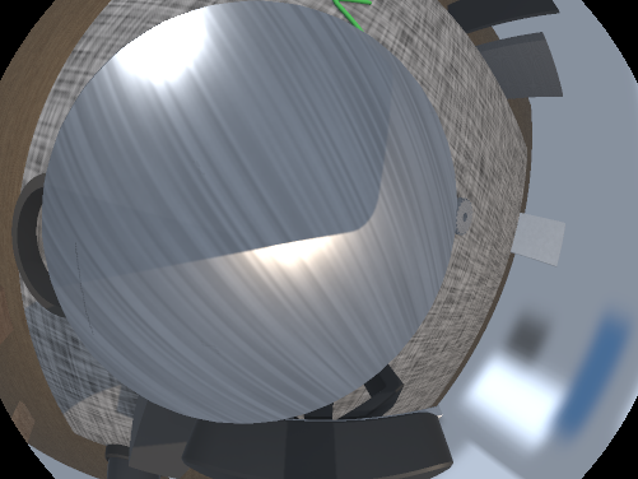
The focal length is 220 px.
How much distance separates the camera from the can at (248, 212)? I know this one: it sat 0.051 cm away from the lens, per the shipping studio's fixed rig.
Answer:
Roughly 1.9 cm. The 0.051 cm figure must have the wrong number or unit.
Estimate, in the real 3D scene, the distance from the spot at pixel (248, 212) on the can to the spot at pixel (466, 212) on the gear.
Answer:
28.2 cm
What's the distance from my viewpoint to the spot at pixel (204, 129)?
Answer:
1.6 cm
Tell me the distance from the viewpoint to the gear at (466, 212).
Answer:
22.8 cm
